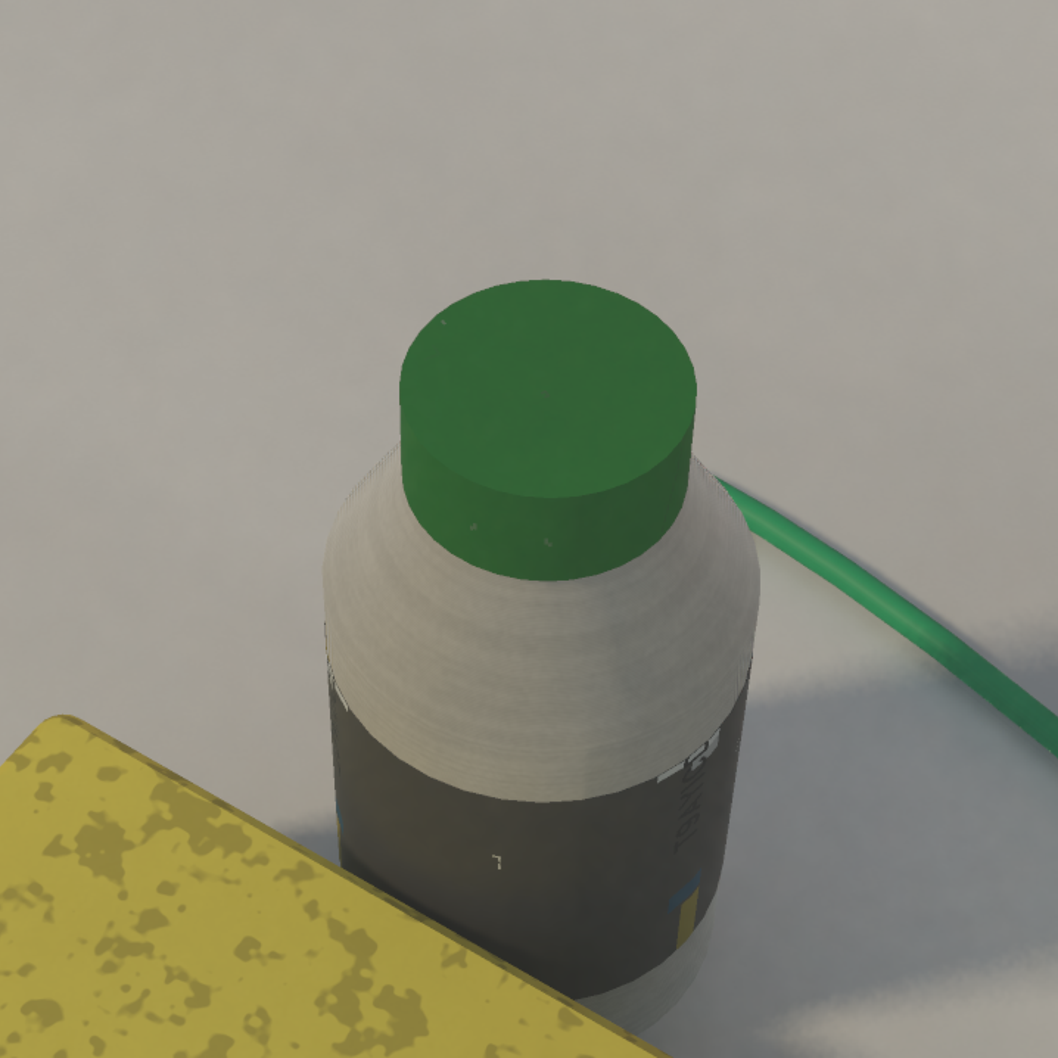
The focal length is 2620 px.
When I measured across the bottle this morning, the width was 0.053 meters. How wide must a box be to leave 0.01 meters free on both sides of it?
0.073 meters.

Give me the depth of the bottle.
0.308 meters.

